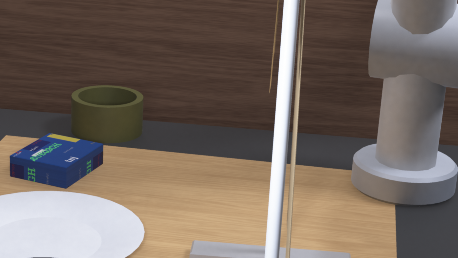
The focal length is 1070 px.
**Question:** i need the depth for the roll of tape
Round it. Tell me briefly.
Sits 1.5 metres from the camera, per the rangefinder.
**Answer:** In camera coordinates, the roll of tape has a depth of 1.5 metres.

